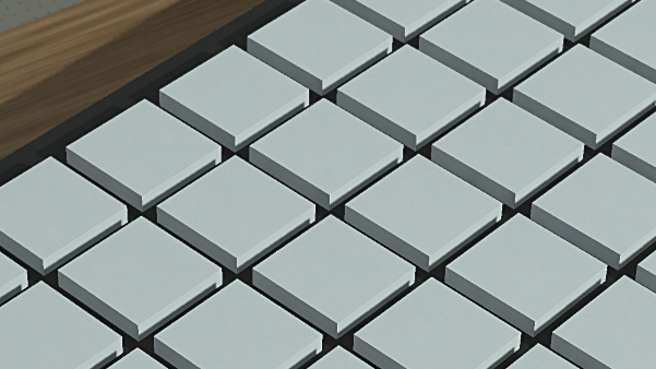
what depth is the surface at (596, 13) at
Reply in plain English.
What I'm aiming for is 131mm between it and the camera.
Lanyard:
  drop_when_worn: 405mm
It's 376mm away.
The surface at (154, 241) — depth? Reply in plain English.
Approximately 332mm.
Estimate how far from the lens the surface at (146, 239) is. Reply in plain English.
About 332mm.
